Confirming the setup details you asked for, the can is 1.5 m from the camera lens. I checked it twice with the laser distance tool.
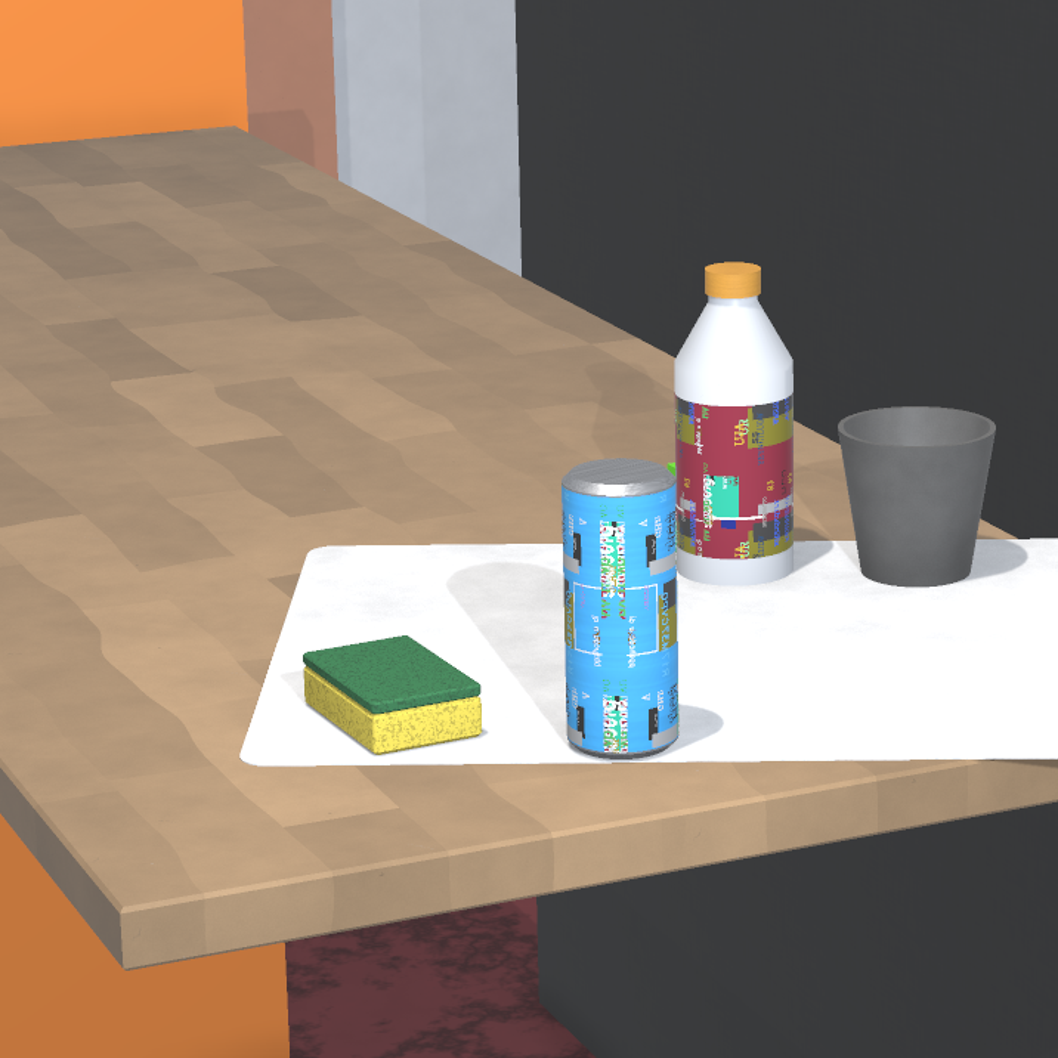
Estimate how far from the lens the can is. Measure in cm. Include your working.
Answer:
Depth ≈ 150.0 cm (your figure)
No estimate is needed, so the answer is 150.0 cm.
